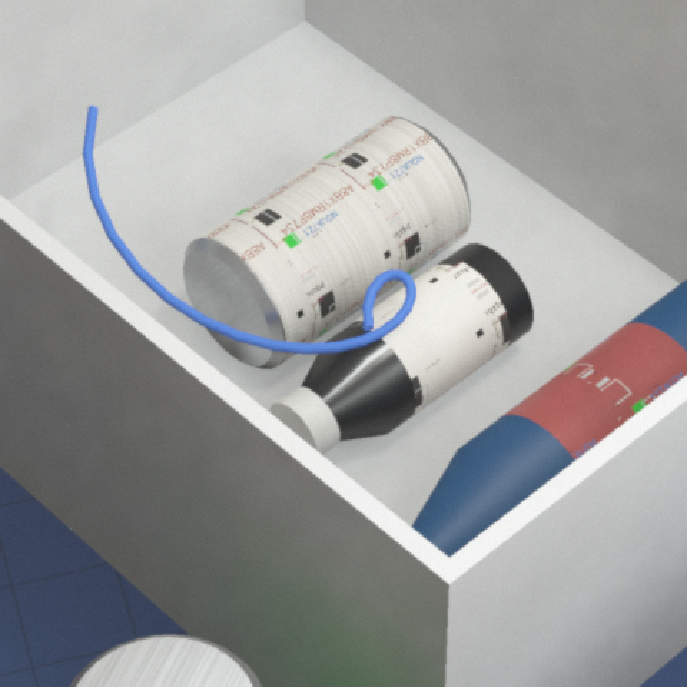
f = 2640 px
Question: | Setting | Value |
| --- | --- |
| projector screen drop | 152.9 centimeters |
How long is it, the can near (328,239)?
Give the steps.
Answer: Depth ≈ 117.3 cm
Endpoints: (210, 318), (456, 160)
Apparent size = √((456 − 210)² + (318 − 160)²) = 292 px
Actual size = depth × apparent size / focal length = 117.3 × 292 / 2640 = 13.0 cm
